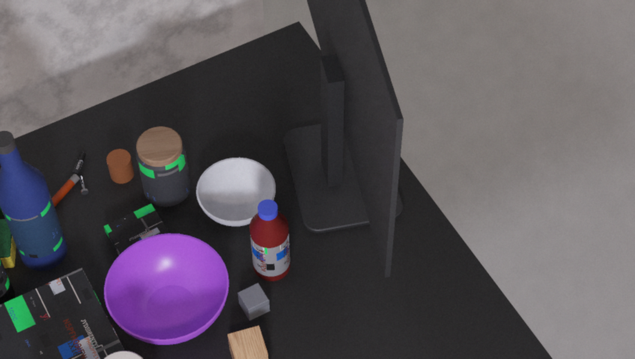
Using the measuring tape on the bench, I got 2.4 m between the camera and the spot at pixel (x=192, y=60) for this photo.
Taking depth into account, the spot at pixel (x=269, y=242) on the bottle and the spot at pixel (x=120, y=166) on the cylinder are 0.3 m apart.
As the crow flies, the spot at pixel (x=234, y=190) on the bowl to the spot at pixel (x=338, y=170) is 0.2 m.
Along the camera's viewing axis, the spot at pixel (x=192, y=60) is 2.4 m out.
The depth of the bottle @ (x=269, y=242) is 1.8 m.
